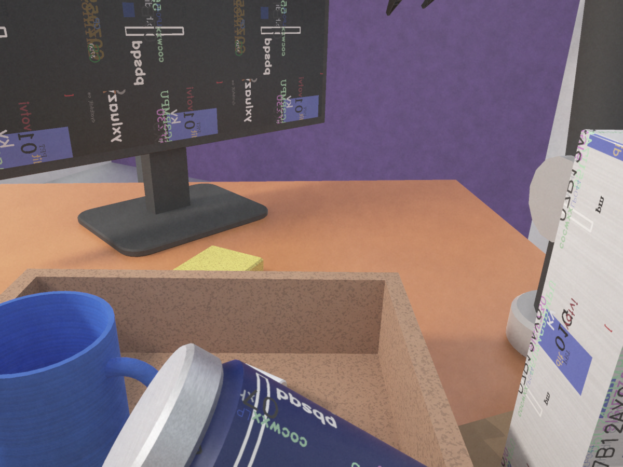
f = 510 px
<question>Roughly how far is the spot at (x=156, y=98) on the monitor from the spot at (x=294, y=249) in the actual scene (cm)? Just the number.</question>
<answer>25.6</answer>
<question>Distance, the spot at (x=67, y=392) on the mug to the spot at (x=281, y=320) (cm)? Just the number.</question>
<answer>19.1</answer>
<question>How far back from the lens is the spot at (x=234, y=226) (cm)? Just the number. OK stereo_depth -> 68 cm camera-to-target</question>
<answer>68</answer>
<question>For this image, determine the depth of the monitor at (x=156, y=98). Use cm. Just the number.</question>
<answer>63.2</answer>
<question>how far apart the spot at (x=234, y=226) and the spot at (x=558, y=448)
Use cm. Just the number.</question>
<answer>50.1</answer>
